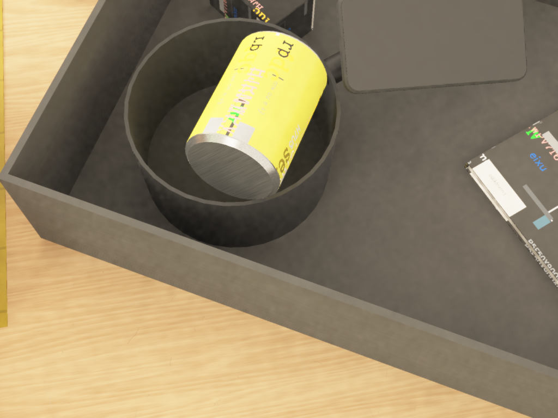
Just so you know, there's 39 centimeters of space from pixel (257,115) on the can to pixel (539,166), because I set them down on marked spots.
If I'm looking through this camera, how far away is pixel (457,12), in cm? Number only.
86.8
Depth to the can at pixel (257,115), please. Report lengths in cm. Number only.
76.4
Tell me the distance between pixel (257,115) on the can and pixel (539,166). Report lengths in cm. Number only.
39
